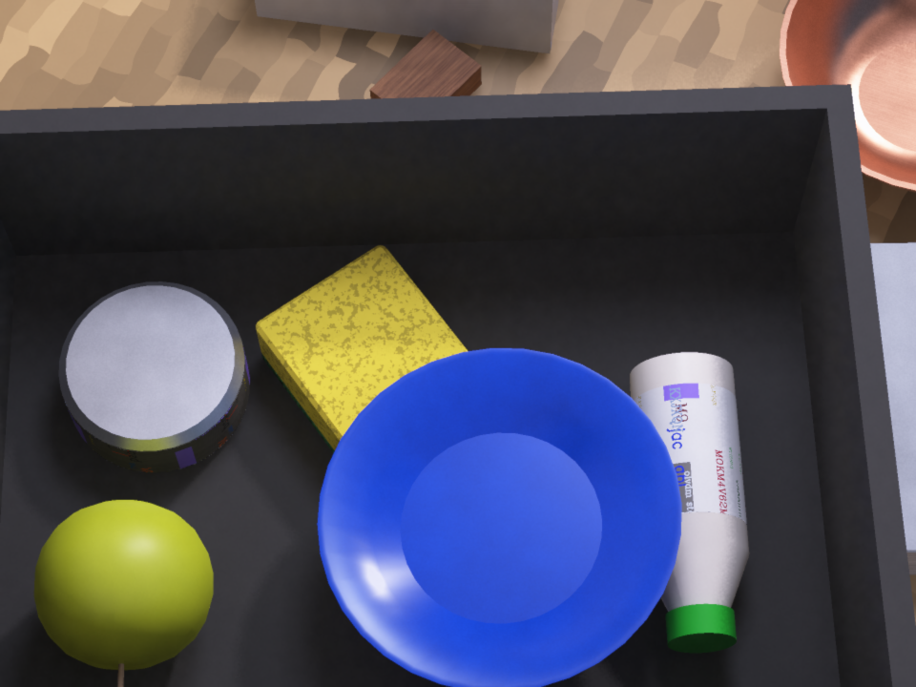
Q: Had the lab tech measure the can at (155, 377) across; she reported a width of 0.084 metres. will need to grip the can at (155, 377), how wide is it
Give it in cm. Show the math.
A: Actual size = 8.4 cm (given)
So the width is 8.4 cm.
